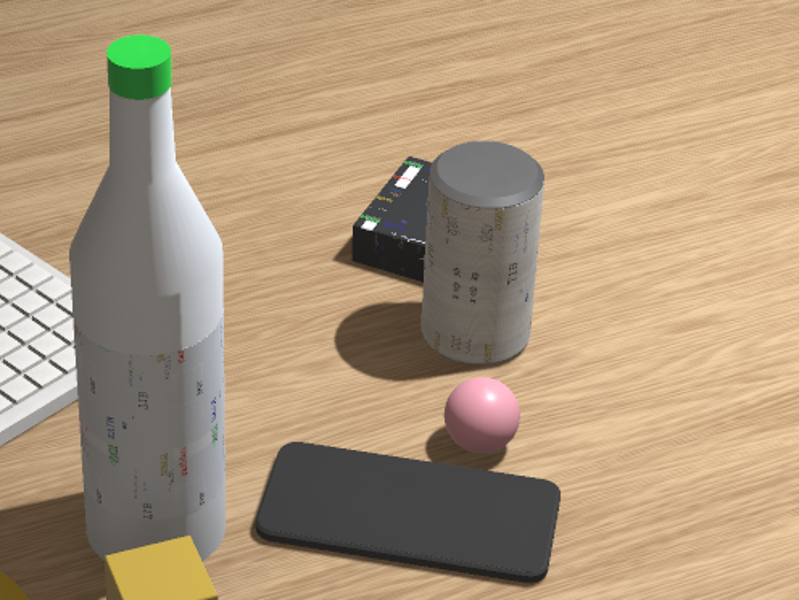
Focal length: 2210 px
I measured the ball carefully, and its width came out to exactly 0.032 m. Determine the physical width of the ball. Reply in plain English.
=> 0.032 m wide.
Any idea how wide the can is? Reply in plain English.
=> 0.05 m
